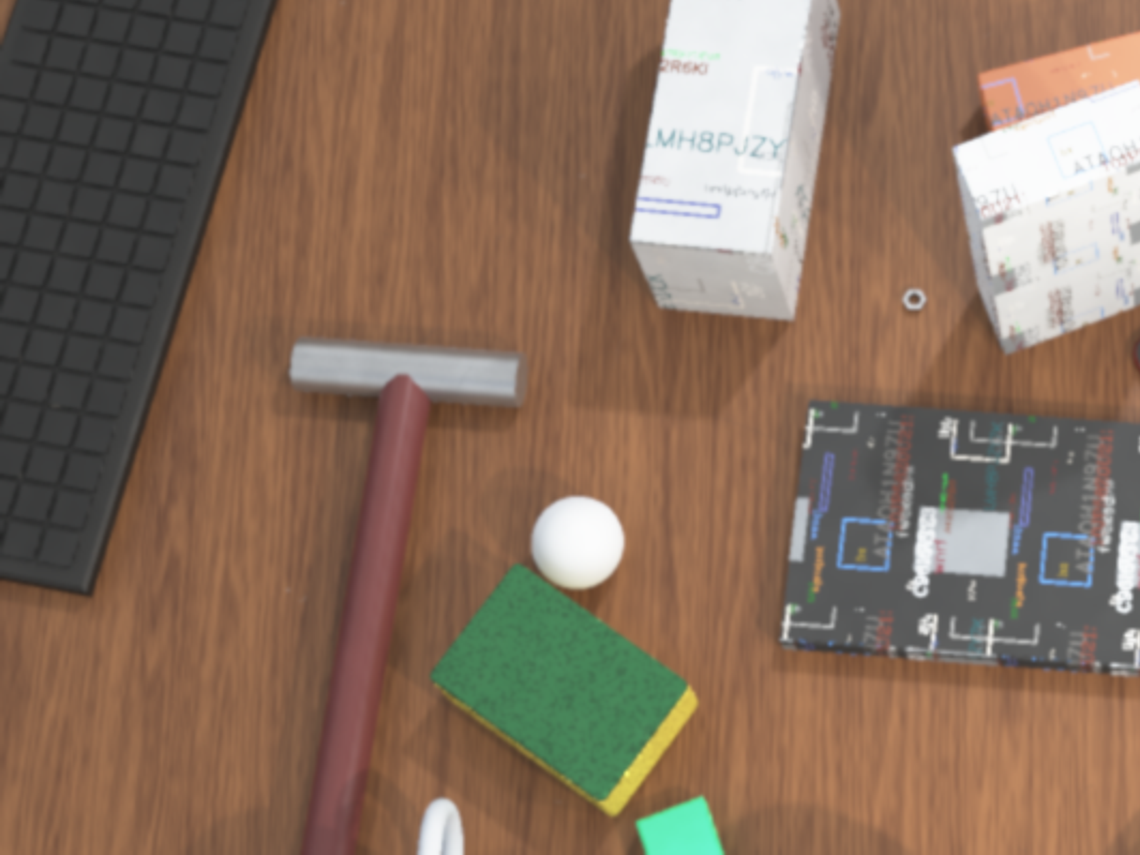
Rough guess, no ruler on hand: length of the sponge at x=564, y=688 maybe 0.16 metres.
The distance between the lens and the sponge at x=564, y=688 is 1.58 metres.
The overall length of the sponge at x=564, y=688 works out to 0.11 metres.
